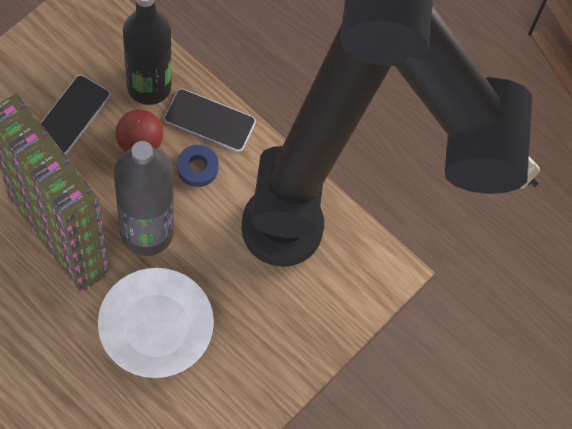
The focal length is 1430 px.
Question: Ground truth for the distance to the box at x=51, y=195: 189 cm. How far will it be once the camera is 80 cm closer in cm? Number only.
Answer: 109

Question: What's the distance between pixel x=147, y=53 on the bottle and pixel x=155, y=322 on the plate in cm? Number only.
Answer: 40

